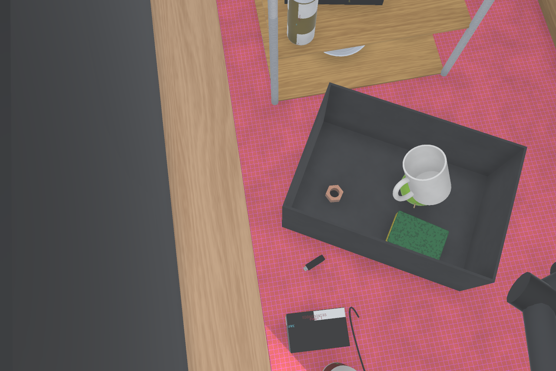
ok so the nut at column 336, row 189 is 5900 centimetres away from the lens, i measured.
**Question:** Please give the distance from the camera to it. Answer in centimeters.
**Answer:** That 5900 centimetres doesn't fit this picture. I'd estimate 104.5 centimetres.

